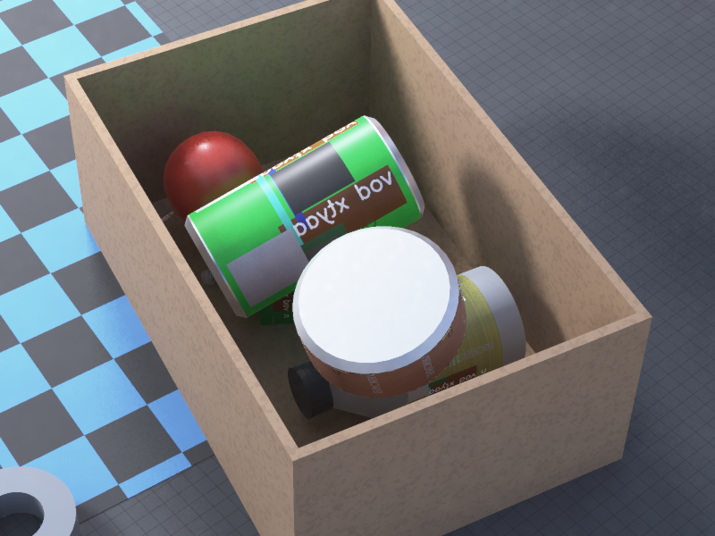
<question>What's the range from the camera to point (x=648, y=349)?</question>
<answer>roughly 102.2cm</answer>
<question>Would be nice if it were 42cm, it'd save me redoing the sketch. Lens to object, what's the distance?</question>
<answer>roughly 102.2cm</answer>
